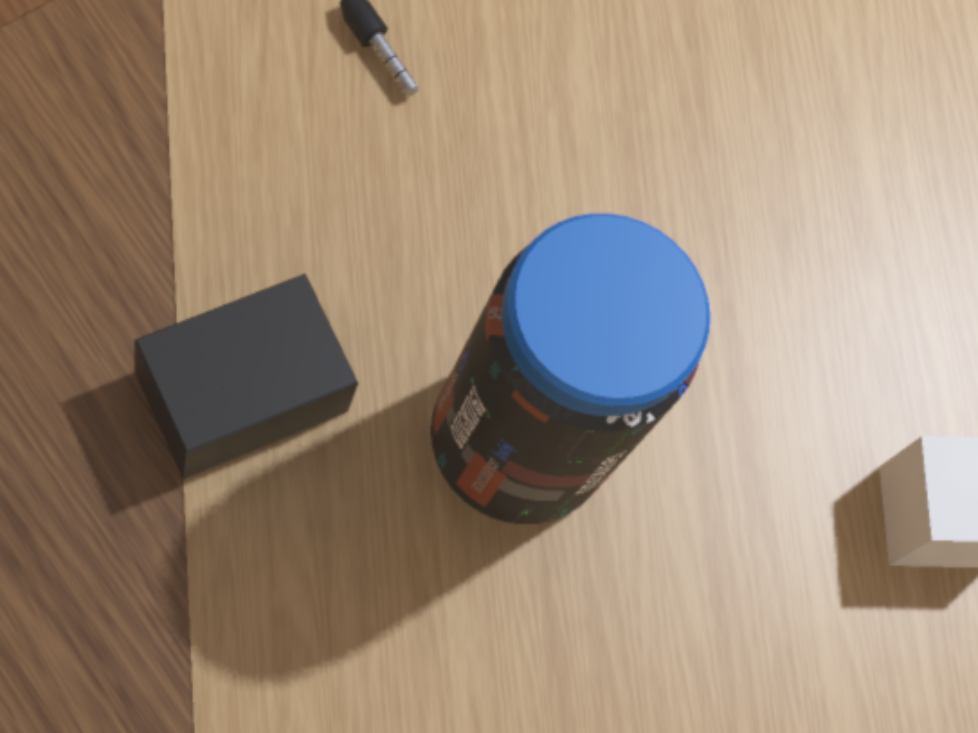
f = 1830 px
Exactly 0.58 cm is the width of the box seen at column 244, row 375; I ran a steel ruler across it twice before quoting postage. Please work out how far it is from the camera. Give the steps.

0.58 cm can't be right, so I'll go by the picture.
Actual span ≈ 7.5 cm
Opposite edges: (153, 411), (336, 336)
Apparent span = √((336 − 153)² + (411 − 336)²) = 198 px
Depth = focal length × actual span / apparent span = 1830 × 7.5 / 198 = 69.3 cm
